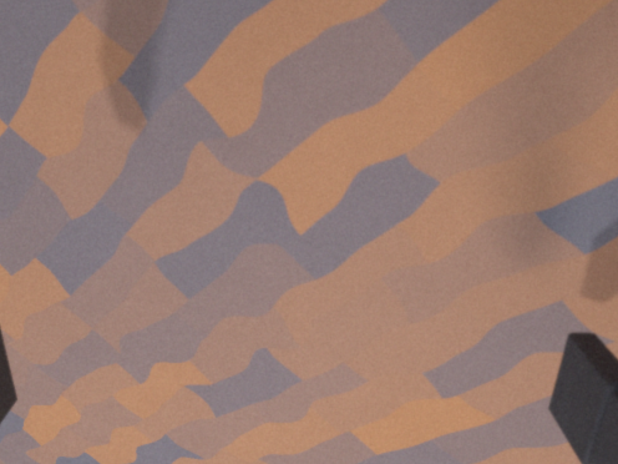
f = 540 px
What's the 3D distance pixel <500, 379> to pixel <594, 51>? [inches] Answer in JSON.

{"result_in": 3.3}

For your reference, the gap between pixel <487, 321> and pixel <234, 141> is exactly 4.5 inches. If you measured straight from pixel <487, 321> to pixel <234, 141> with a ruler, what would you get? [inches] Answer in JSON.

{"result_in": 4.5}

